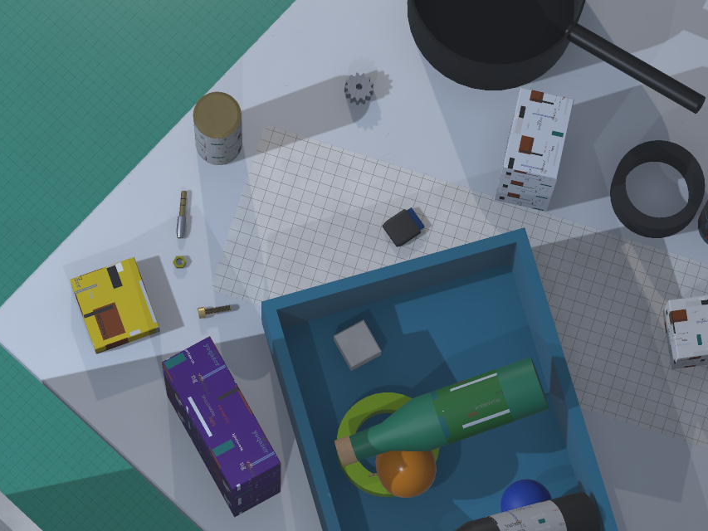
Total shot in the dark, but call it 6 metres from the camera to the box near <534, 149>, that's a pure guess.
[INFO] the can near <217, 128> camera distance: 4 metres
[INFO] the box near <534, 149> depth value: 4 metres
